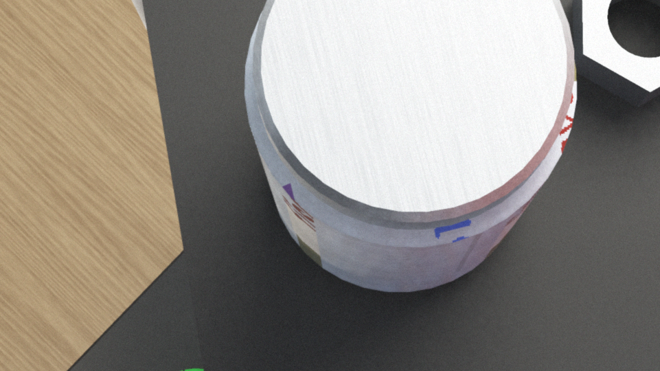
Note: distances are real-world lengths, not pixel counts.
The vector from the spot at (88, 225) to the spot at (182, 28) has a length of 1263 mm.
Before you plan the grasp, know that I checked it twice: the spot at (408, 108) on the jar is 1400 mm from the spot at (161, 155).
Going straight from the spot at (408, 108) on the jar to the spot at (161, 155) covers 1400 mm.
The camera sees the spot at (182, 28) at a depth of 460 mm.
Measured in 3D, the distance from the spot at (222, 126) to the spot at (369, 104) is 136 mm.
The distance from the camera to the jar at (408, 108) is 325 mm.
